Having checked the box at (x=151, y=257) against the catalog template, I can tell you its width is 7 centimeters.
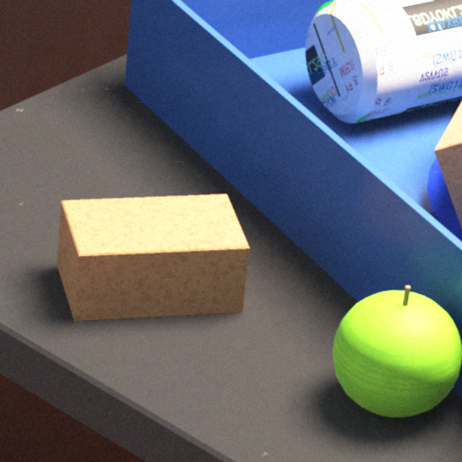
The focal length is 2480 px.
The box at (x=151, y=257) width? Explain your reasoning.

Actual size = 7.0 cm, as given
Answer: 7.0 cm
